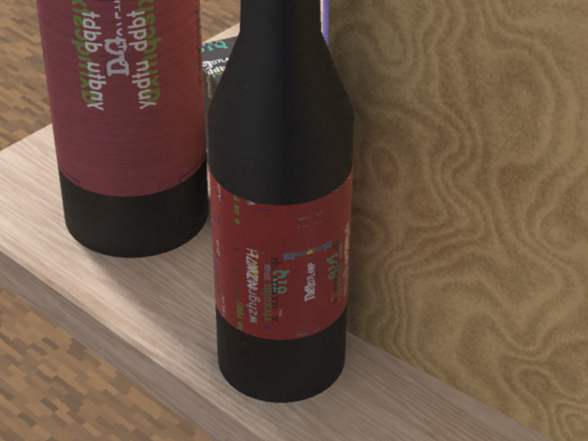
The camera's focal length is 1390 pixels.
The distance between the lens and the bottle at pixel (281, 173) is 54.9 centimetres.
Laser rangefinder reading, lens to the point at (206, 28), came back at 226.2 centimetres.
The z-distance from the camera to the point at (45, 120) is 206.3 centimetres.
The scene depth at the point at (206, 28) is 226.2 centimetres.
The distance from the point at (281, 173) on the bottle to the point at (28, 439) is 110.6 centimetres.
